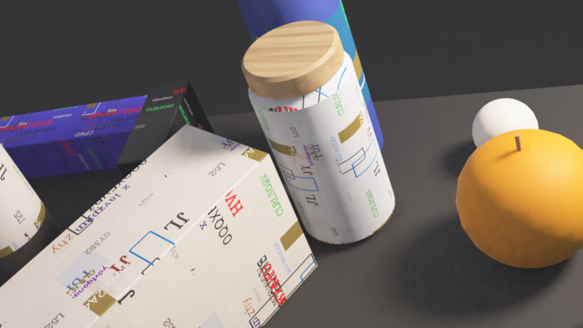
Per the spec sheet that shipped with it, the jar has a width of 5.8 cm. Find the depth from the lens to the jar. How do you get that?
True span: about 5.8 cm (as stated)
Edge pixels: (271, 149), (369, 116)
Span in the image = sqrt((369 - 271)^2 + (149 - 116)^2) = 103 px
Focal length: about 790 px
Depth = focal length * true span / span in the image = 790 * 5.8 / 103 = 44.5 cm
